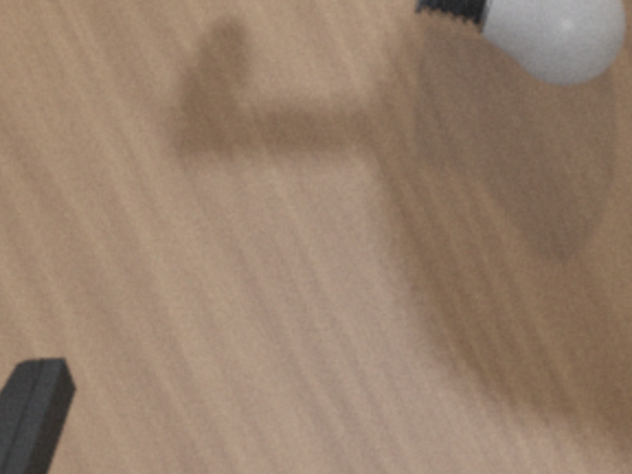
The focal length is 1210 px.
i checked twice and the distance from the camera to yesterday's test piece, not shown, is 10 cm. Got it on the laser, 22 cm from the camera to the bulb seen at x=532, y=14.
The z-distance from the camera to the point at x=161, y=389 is 27 cm.
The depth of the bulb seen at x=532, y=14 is 22 cm.
